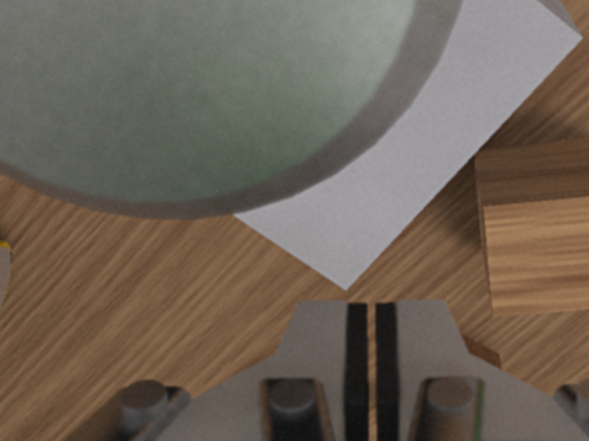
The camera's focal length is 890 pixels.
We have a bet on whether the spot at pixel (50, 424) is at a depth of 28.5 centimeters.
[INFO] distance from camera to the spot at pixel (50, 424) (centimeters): 27.5
